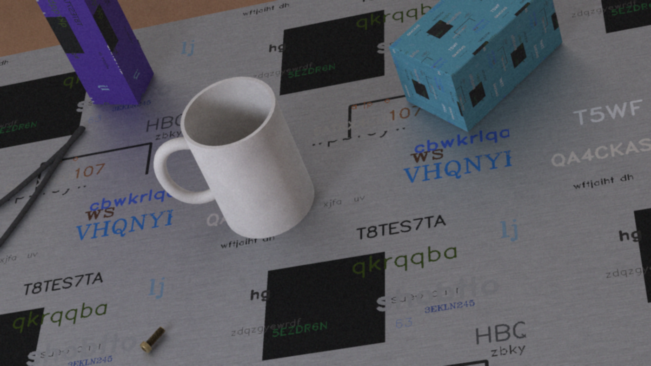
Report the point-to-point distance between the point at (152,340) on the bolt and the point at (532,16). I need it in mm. 397 mm.
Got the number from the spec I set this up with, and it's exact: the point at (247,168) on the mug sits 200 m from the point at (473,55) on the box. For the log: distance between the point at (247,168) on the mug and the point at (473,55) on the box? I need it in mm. Roughly 200 mm. The 200 m figure must have the wrong number or unit.
